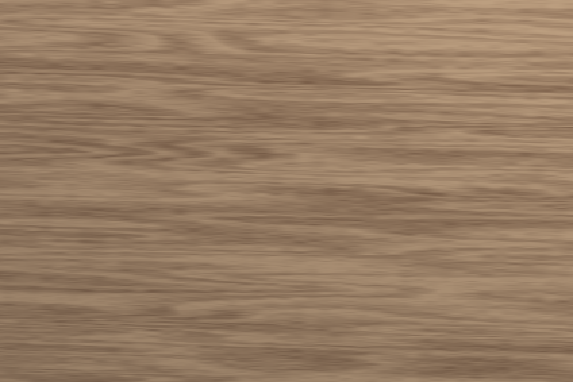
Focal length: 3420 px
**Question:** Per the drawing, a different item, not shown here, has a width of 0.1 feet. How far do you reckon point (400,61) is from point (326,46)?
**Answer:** Approximately 0.1 feet

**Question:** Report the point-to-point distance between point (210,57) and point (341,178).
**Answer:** Approximately 0.3 feet

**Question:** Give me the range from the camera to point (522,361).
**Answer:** Approximately 5.6 feet

